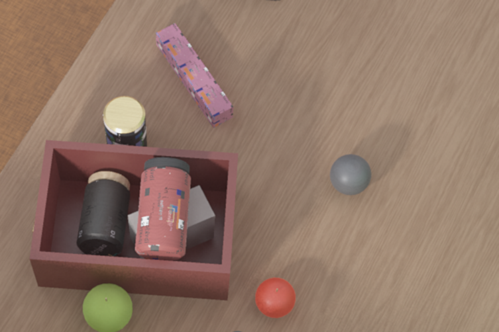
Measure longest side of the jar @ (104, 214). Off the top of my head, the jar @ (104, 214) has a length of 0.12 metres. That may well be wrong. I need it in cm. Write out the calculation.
Distance from the camera: about 195.5 cm
Endpoints: (98, 255), (110, 171)
Size in pixels = sqrt((110 - 98)^2 + (255 - 171)^2) = 85 px
Focal length: about 1240 px
Actual size = distance from the camera * size in pixels / focal length = 195.5 * 85 / 1240 = 13.4 cm
